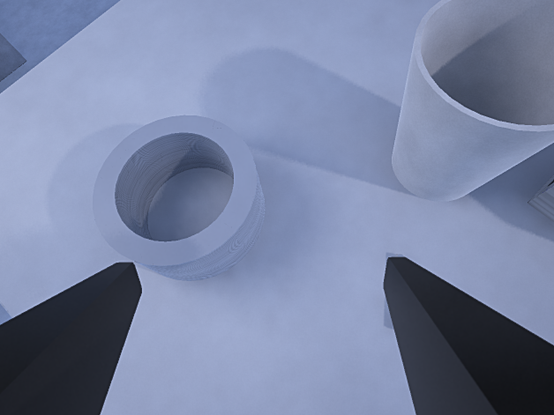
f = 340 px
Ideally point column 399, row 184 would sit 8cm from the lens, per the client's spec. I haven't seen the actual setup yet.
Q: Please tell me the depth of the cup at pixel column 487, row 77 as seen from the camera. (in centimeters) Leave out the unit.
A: 21.5
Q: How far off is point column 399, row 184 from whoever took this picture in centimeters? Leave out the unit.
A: 25.1
